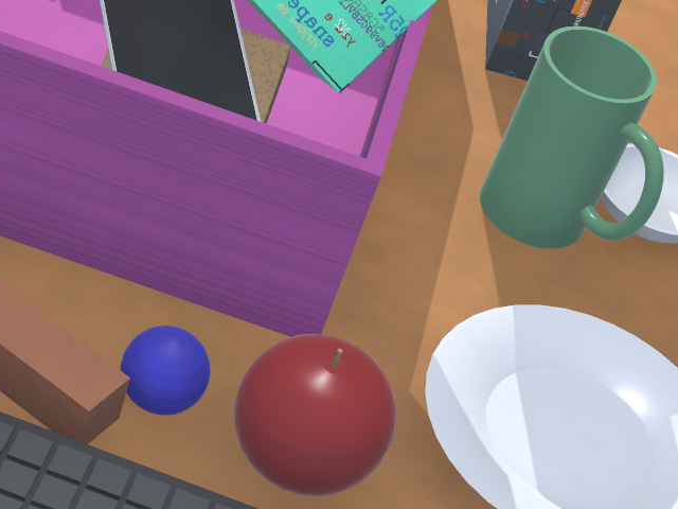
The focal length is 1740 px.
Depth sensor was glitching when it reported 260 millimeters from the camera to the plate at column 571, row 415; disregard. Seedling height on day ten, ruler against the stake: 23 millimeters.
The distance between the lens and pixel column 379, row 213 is 985 millimeters.
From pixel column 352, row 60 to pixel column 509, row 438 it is 213 millimeters.
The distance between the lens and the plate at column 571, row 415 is 906 millimeters.
